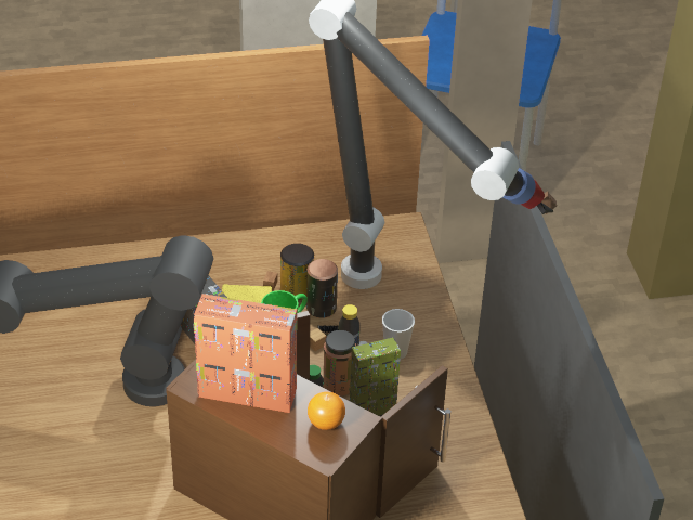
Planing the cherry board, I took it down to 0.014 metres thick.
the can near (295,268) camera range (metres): 3.3
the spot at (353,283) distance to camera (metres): 3.4
